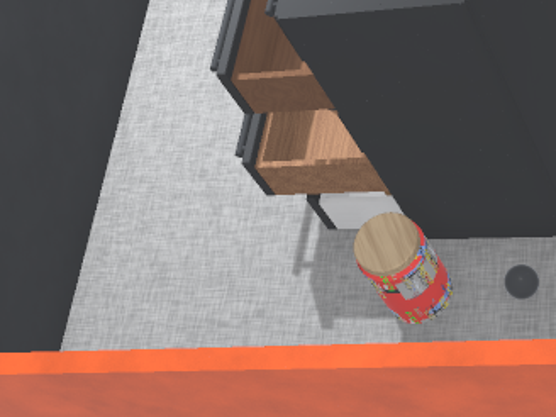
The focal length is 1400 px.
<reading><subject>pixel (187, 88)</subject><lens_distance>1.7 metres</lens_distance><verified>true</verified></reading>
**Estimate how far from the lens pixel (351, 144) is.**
1.45 metres

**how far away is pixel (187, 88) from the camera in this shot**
1.7 metres

